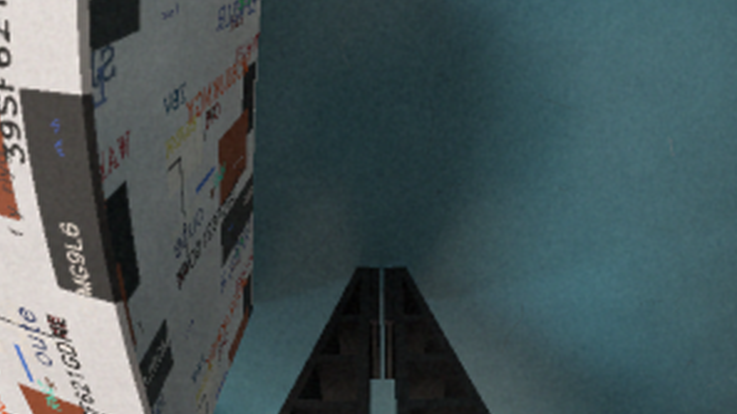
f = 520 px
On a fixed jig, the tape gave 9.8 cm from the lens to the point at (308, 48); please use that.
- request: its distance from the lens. 9.8 cm
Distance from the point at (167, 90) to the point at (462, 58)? approximately 5.8 cm
